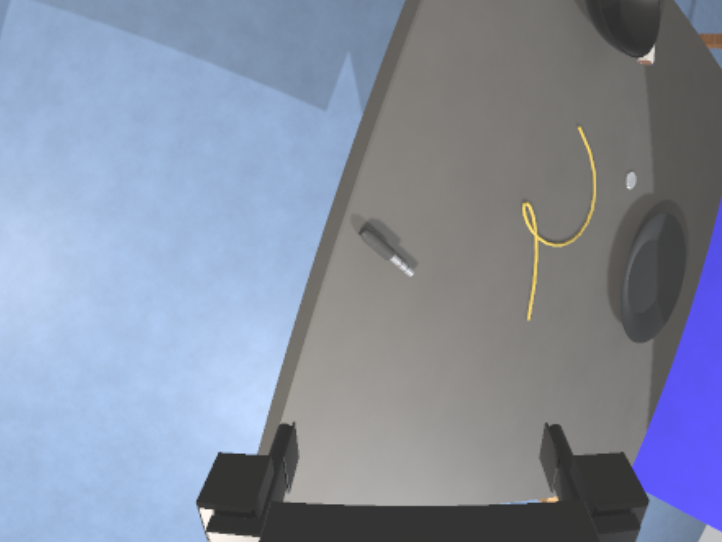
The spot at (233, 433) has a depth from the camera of 1224 mm.
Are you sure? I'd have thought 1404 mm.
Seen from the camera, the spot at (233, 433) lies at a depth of 1224 mm.
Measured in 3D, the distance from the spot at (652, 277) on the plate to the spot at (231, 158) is 834 mm.
